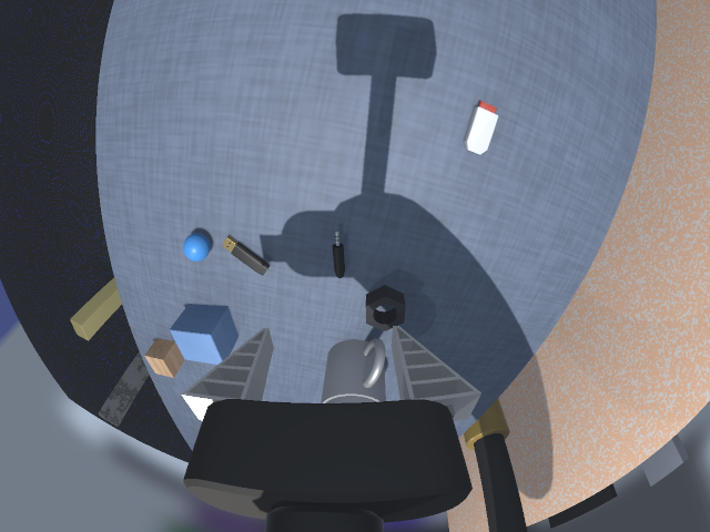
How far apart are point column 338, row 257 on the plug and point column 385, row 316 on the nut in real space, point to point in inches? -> Around 3.3 inches.
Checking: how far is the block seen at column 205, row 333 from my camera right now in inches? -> Around 10.3 inches.
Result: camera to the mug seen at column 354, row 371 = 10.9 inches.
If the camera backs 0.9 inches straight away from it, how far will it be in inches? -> 11.8 inches.
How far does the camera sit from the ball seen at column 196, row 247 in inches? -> Around 9.4 inches.
